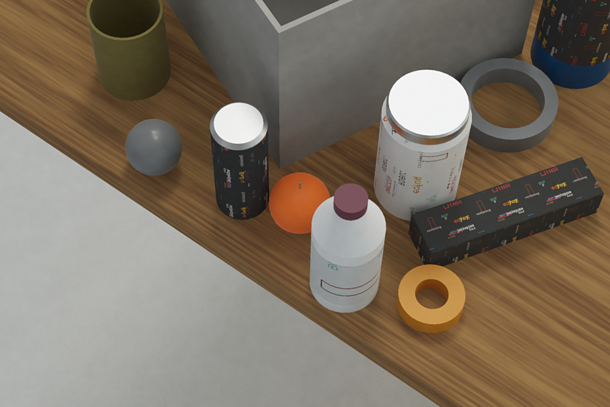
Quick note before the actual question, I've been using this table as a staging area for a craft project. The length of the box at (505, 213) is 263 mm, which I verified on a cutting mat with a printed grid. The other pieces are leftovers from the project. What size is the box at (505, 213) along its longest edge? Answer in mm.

263 mm

